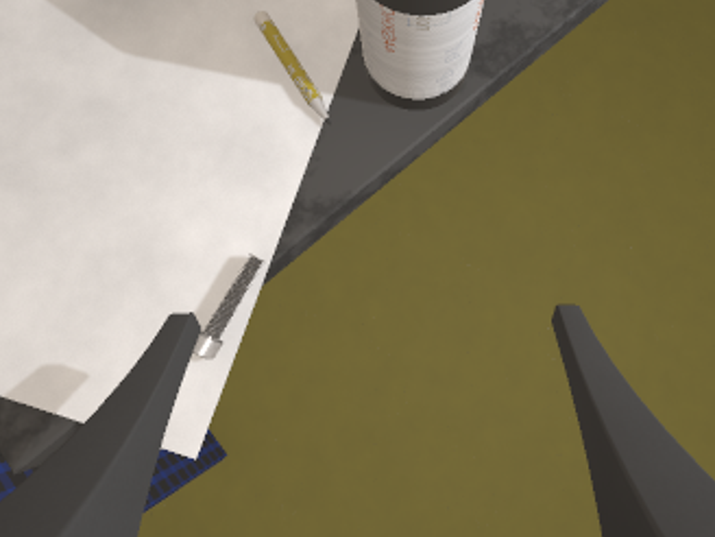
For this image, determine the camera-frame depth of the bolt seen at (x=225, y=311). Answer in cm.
26.9
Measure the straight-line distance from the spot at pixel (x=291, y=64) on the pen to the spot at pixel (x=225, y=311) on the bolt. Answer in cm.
15.5
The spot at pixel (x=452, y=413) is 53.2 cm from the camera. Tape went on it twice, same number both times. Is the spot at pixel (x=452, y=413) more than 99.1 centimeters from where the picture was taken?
No.
